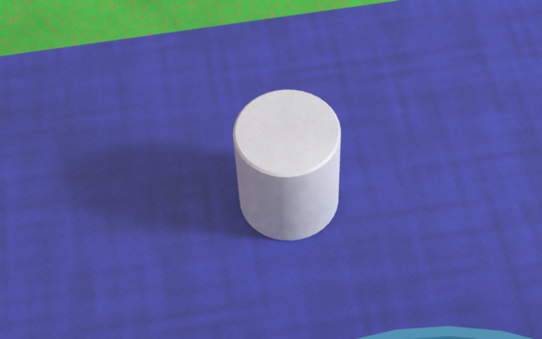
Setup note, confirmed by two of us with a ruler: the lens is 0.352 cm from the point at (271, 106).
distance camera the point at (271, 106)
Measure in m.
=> That 0.352 cm doesn't fit this picture. I'd estimate 0.352 m.
